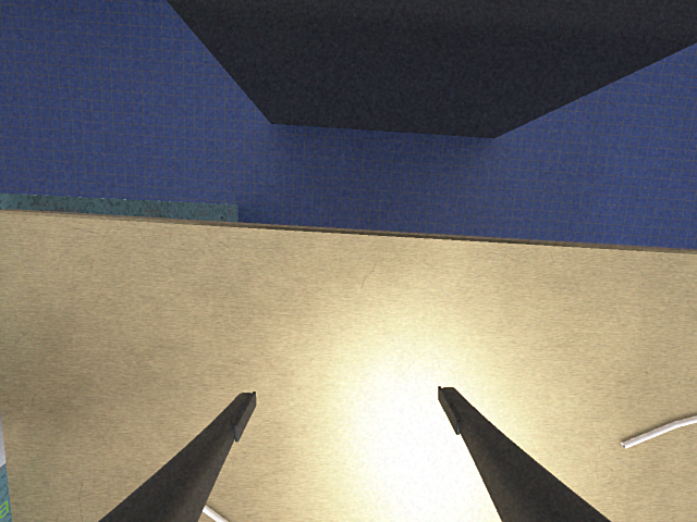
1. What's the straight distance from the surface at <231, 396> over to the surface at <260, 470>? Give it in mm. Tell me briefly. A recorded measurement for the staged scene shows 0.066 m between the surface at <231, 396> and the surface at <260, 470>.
From what you told me, 66 millimetres.
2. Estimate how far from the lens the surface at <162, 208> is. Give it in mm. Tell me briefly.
679 millimetres from the camera.
